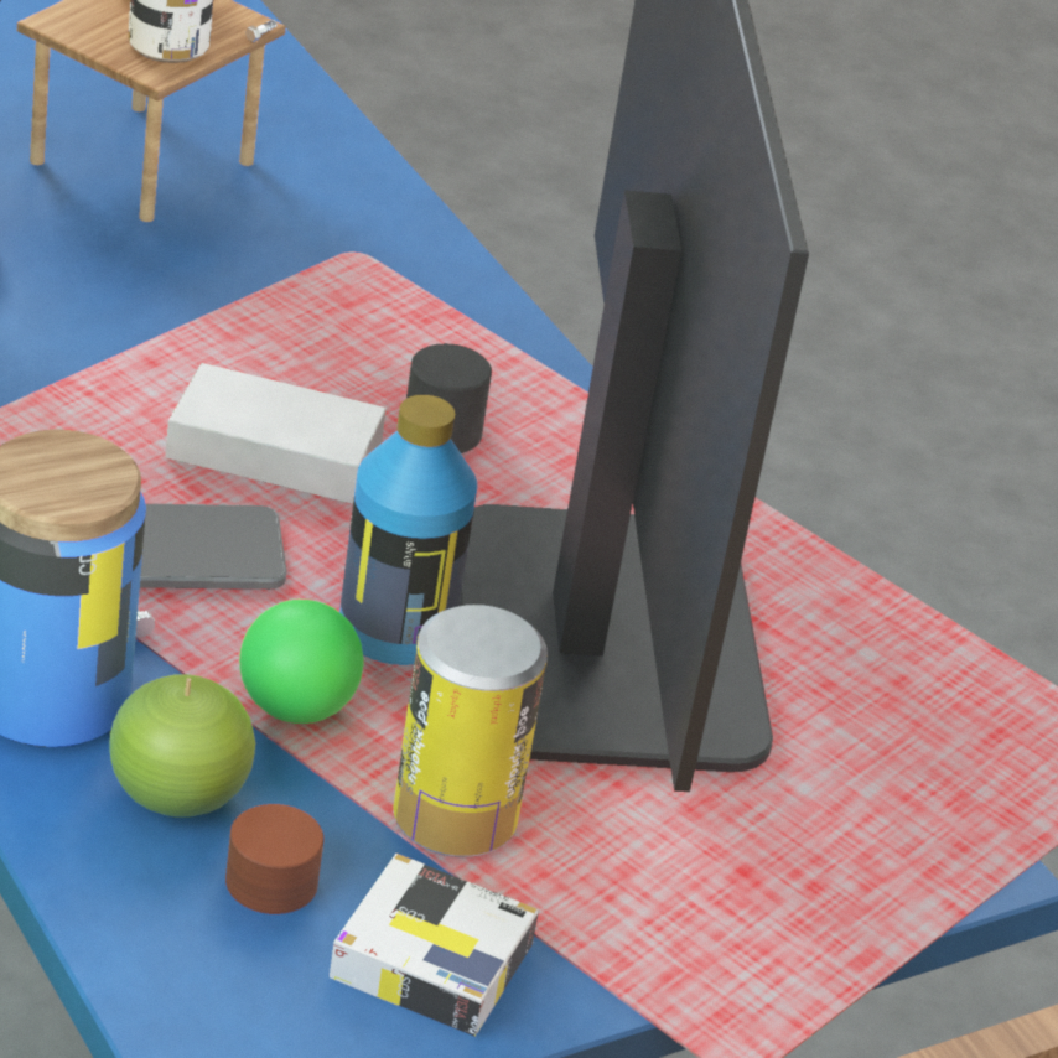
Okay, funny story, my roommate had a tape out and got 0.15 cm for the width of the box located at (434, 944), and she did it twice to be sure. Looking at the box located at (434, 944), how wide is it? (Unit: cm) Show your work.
0.15 cm can't be right, so I'll go by the picture.
Depth ≈ 160.3 cm
Opposite edges: (356, 911), (512, 975)
Apparent size = √((512 − 356)² + (975 − 911)²) = 169 px
Focal length ≈ 3240 px
Physical size = depth × apparent size / focal length = 160.3 × 169 / 3240 = 8.4 cm
